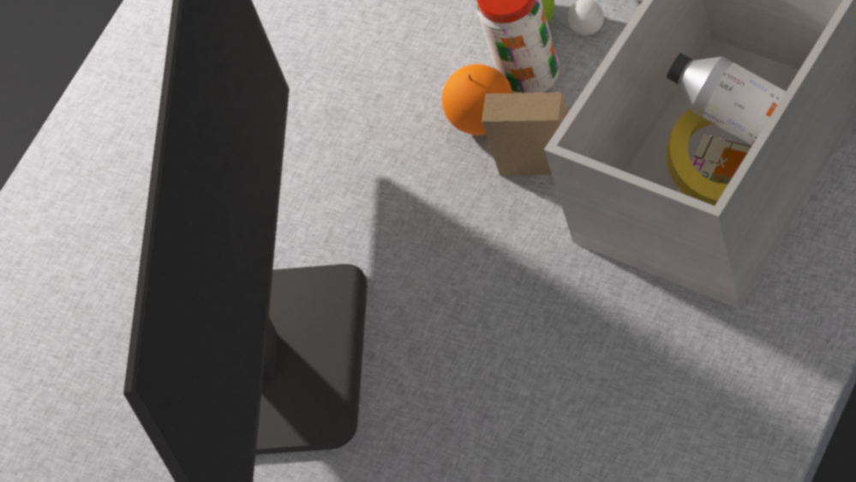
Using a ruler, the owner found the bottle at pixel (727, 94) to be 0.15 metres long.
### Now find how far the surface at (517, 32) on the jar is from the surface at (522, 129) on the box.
0.14 metres

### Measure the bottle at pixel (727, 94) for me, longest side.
0.15 metres

